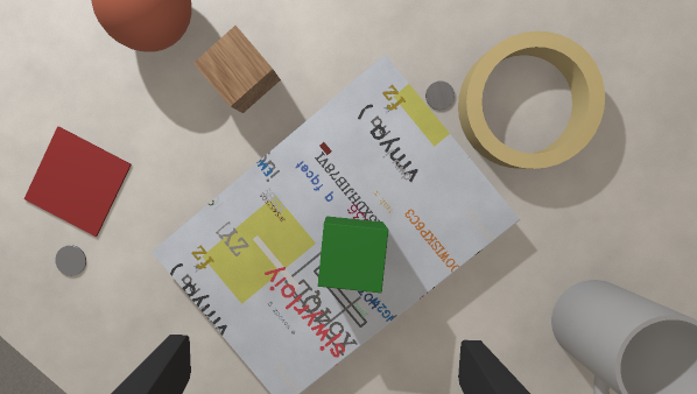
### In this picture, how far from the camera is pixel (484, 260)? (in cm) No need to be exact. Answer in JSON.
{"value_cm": 36}

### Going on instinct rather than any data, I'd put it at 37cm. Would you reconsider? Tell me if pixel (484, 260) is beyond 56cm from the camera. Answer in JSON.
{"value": false}

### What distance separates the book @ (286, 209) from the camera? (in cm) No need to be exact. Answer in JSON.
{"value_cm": 34}

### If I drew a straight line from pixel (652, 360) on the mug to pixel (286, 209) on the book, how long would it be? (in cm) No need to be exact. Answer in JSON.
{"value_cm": 29}

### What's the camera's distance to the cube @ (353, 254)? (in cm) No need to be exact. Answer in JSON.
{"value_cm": 30}

